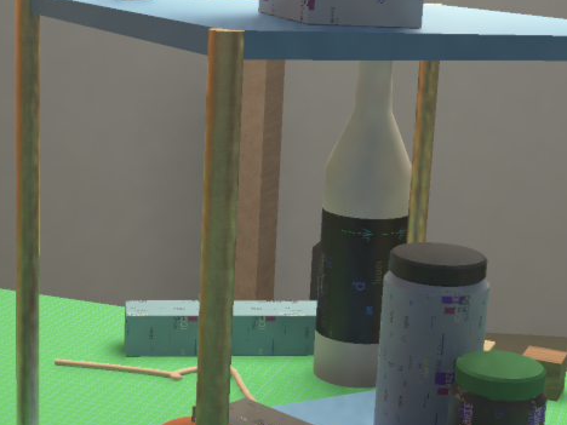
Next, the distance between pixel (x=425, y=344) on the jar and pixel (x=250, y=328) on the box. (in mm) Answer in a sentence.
A string stretched from pixel (x=425, y=344) on the jar to pixel (x=250, y=328) on the box would measure 303 millimeters.
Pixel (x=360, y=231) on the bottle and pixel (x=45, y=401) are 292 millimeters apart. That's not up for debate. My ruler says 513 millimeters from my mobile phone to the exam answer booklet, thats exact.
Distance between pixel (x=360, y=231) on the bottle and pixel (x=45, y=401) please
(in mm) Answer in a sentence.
The straight-line distance between pixel (x=360, y=231) on the bottle and pixel (x=45, y=401) is 292 millimeters.
